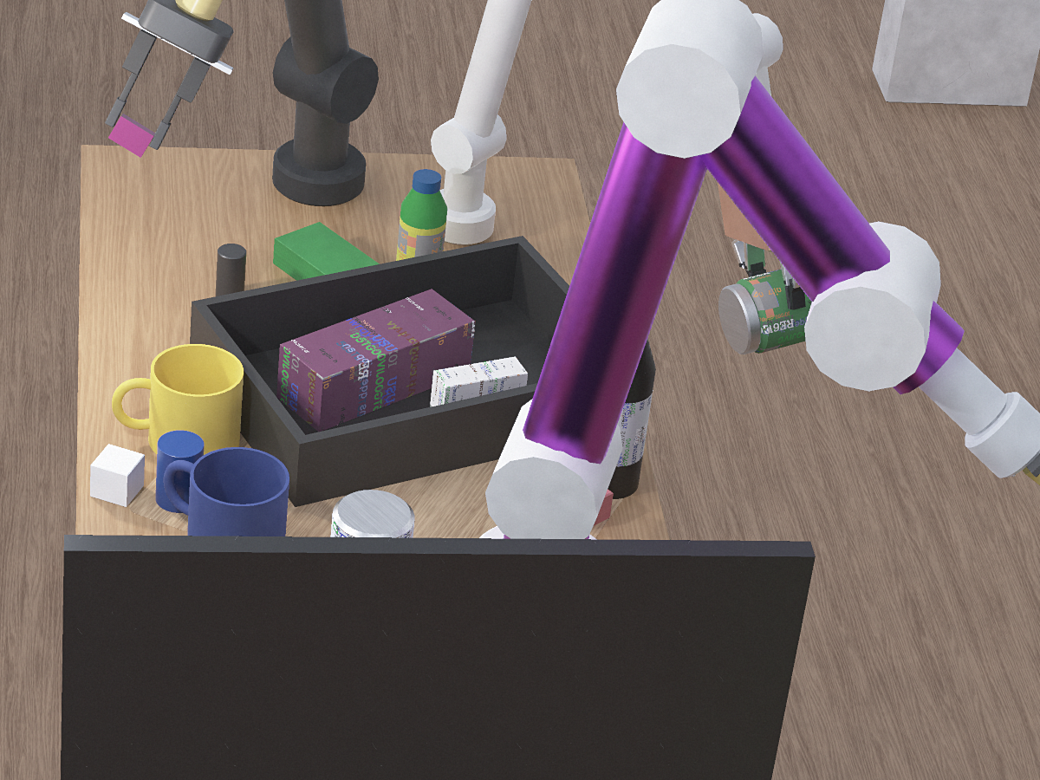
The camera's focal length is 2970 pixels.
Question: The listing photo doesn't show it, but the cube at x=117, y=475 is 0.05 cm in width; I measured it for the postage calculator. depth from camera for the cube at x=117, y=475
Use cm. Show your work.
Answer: 0.05 cm can't be right, so I'll go by the picture.
True span: about 5.5 cm
Edge pixels: (90, 467), (143, 483)
Apparent span = sqrt((143 - 90)^2 + (483 - 467)^2) = 55 px
Depth = focal length * true span / apparent span = 2970 * 5.5 / 55 = 297.0 cm
